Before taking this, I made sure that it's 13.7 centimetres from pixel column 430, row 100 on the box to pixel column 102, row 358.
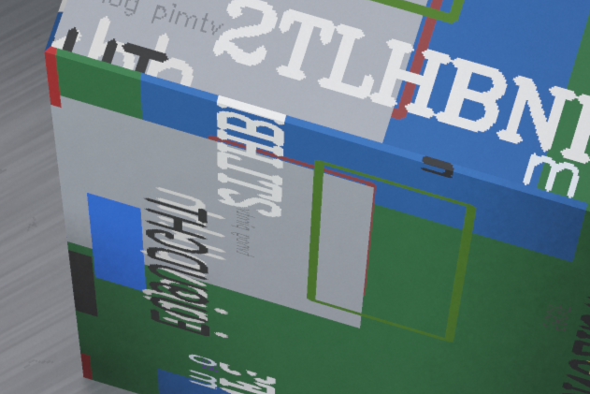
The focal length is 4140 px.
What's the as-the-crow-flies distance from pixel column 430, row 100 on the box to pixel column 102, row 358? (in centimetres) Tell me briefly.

I get 13.7 centimetres.

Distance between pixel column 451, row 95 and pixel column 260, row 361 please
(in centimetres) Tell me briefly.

I get 10.8 centimetres.

